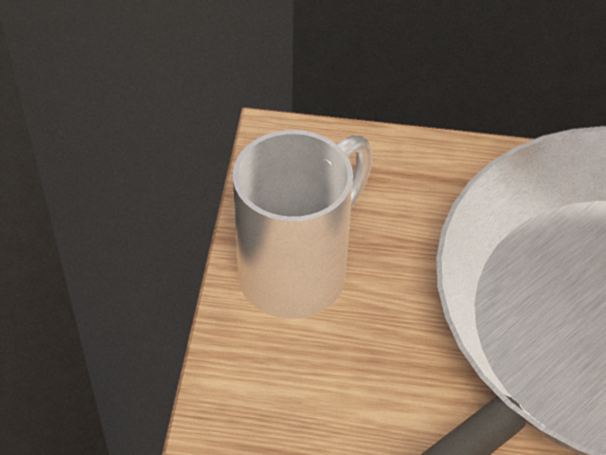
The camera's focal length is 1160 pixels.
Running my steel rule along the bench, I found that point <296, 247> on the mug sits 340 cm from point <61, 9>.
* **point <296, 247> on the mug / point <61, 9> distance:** 340 cm.
